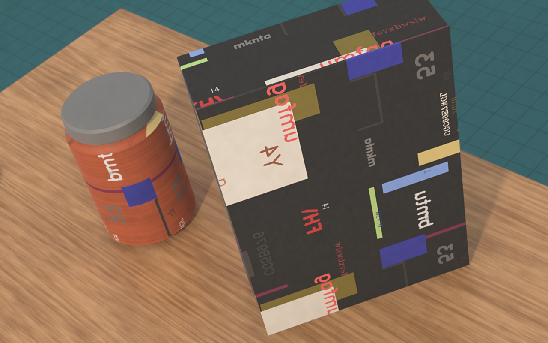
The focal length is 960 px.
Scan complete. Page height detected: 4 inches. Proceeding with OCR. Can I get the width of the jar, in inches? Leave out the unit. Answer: 3.1
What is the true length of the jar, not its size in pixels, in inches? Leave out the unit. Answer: 5.6
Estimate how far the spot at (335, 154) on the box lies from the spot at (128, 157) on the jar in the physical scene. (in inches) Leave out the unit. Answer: 7.4
